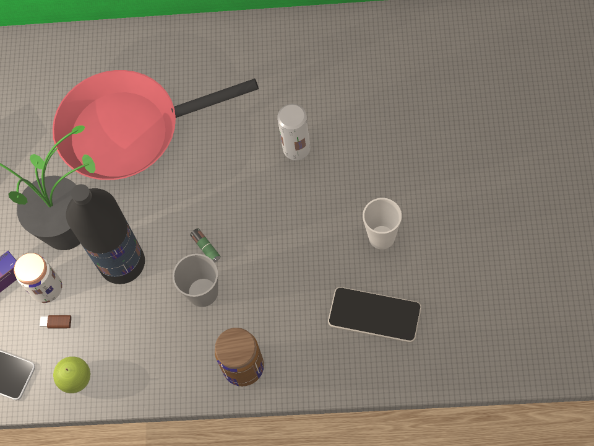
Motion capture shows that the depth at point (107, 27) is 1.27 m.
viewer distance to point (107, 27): 1.27 m.
